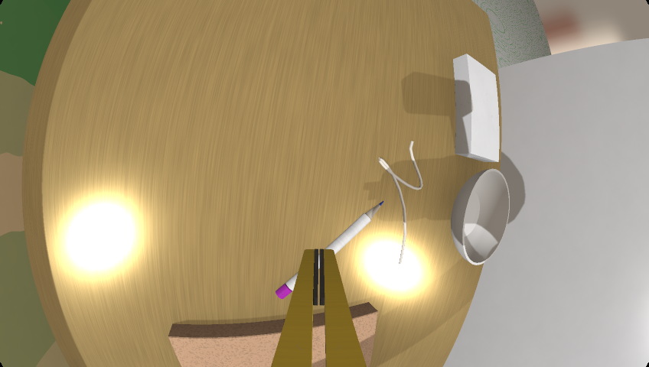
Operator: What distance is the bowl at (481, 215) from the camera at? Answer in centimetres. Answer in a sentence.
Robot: In camera coordinates, the bowl at (481, 215) has a depth of 27.5 cm.
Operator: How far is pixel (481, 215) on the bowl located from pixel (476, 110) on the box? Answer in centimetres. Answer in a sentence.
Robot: The segment joining pixel (481, 215) on the bowl and pixel (476, 110) on the box has a length of 14.8 cm.
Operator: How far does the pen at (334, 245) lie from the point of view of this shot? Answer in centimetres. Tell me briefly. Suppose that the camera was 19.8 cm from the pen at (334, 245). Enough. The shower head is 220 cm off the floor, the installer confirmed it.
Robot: The pen at (334, 245) sits 19.8 cm from the camera.
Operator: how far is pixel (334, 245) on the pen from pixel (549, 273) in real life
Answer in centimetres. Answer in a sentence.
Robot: As the crow flies, pixel (334, 245) on the pen to pixel (549, 273) is 52.2 cm.
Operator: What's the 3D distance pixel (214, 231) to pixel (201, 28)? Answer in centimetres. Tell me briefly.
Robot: The Euclidean distance from pixel (214, 231) to pixel (201, 28) measures 17.8 cm.
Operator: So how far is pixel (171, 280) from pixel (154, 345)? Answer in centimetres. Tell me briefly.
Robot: The distance from pixel (171, 280) to pixel (154, 345) is 9.3 cm.
